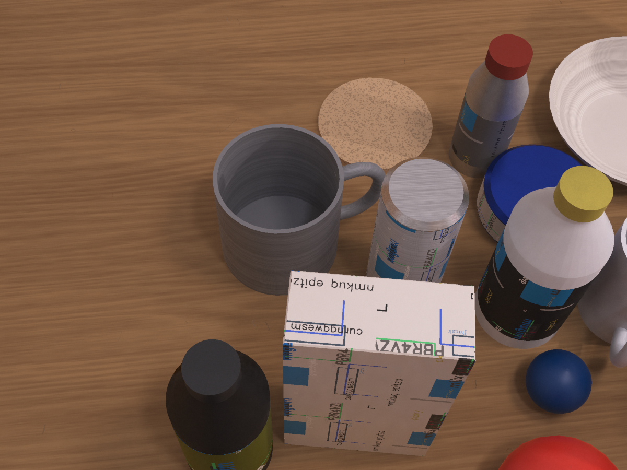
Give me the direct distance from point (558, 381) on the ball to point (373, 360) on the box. 18.4 cm
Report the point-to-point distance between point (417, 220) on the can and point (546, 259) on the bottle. 8 cm
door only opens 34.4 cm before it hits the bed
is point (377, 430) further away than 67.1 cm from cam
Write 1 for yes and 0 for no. 0
